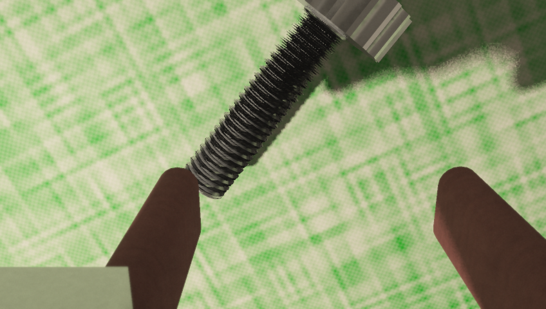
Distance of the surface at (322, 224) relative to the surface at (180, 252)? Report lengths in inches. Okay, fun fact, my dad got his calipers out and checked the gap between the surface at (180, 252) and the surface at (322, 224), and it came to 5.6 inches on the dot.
5.6
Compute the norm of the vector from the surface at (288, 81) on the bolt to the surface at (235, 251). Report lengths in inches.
3.9
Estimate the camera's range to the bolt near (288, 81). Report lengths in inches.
7.3
